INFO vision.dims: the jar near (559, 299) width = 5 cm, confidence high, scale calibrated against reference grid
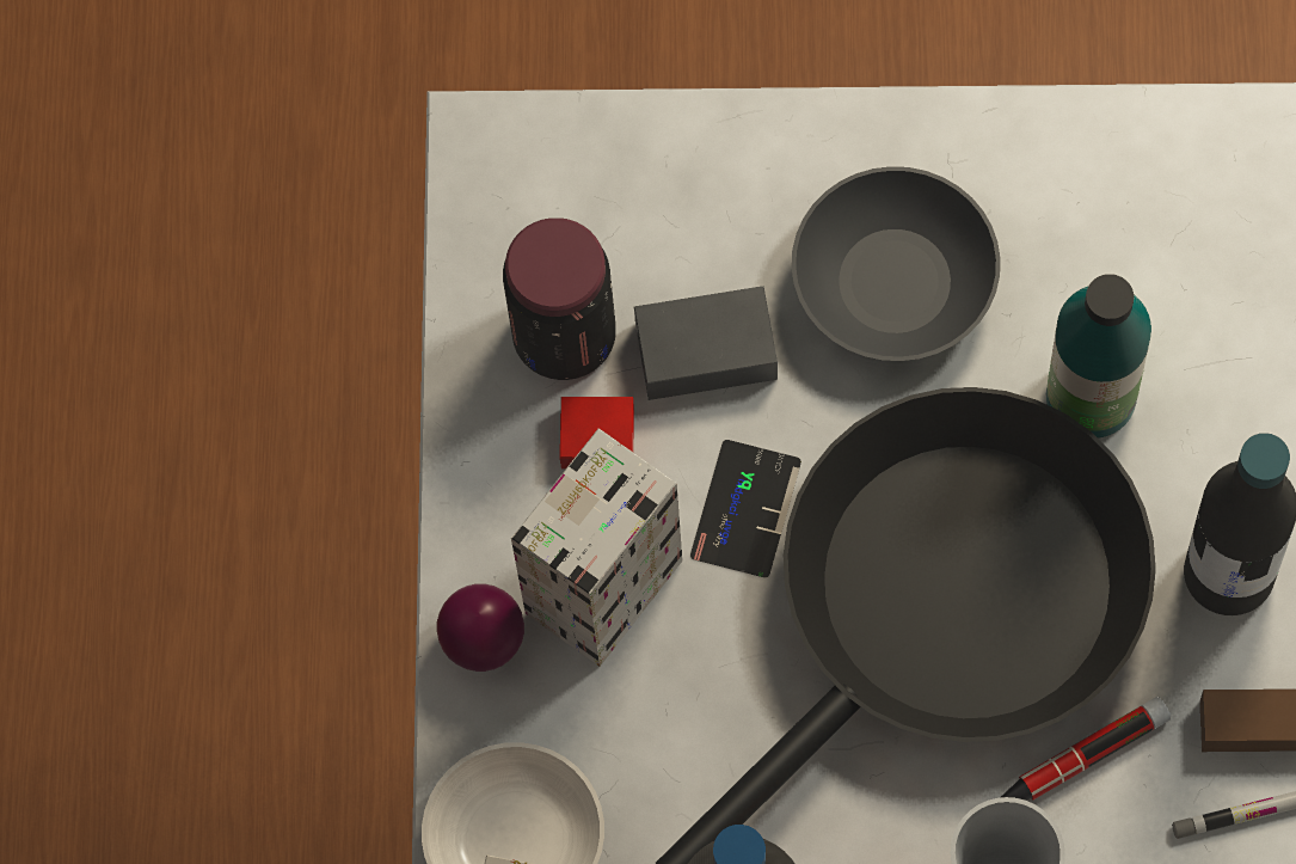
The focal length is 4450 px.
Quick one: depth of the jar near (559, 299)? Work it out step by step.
Actual size = 5.0 cm (given)
Opposite edges: (508, 307), (612, 290)
Size in pixels = √((612 − 508)² + (307 − 290)²) = 105 px
Distance from the camera = focal length × actual size / size in pixels = 4450 × 5.0 / 105 = 211.9 cm
